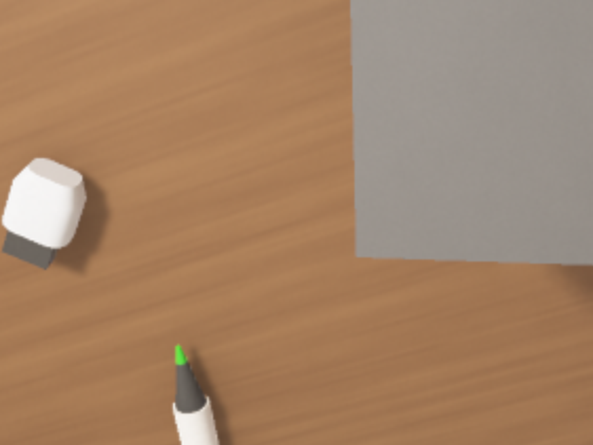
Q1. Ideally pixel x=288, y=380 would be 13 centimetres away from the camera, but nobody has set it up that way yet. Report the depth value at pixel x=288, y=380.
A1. Roughly 31 centimetres from the viewpoint.

